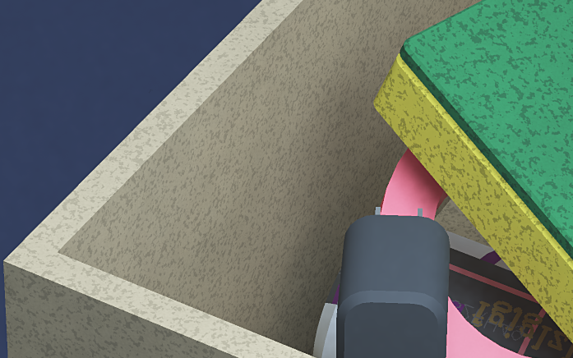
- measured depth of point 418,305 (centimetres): 82.8
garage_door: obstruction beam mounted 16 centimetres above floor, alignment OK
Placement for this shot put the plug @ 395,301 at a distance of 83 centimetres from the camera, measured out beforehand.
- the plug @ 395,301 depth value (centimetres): 83
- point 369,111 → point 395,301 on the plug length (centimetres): 16.4
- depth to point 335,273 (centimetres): 100.8
